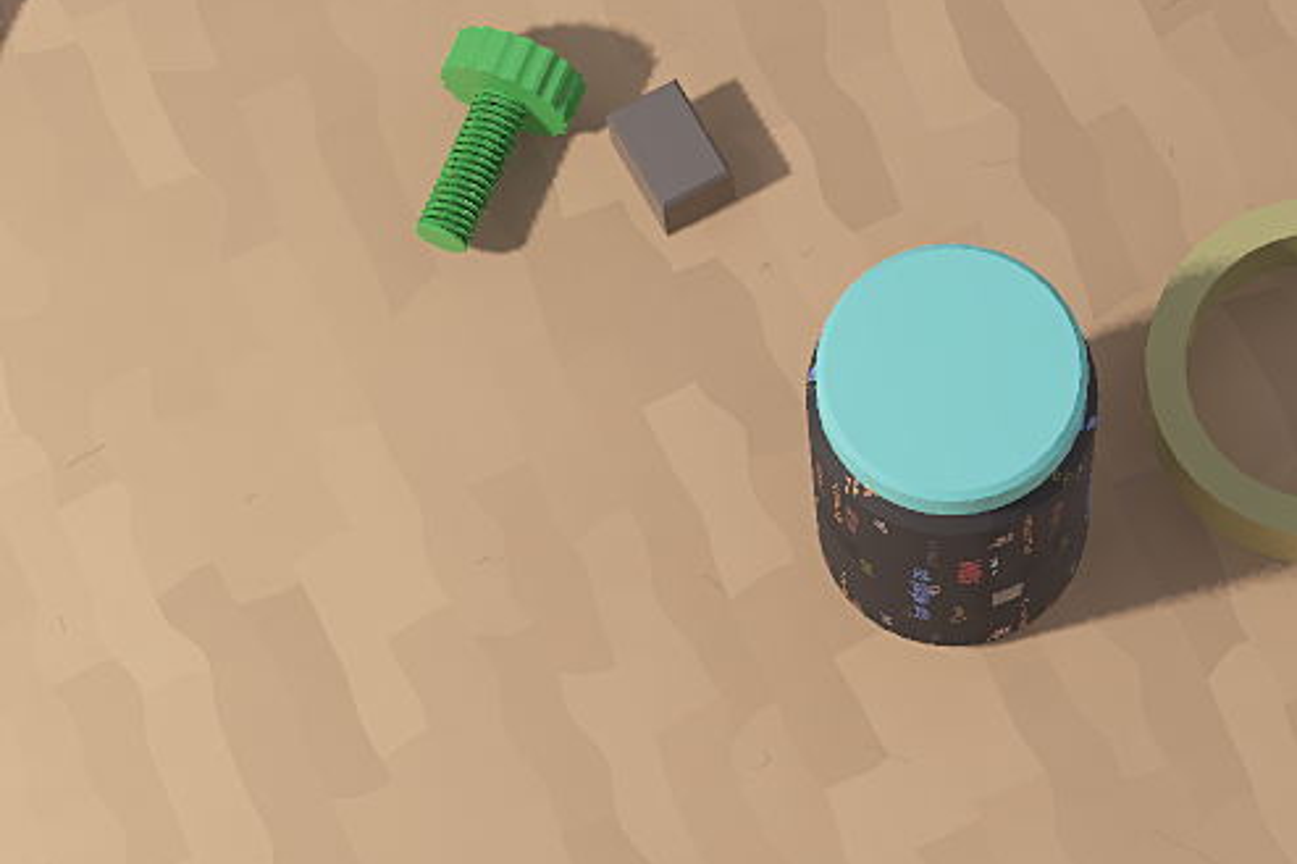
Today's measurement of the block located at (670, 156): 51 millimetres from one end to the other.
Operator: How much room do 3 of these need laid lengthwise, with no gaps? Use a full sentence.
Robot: That comes to 153 millimetres.
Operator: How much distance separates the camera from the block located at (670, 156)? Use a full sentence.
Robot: In camera coordinates, the block located at (670, 156) has a depth of 1818 millimetres.
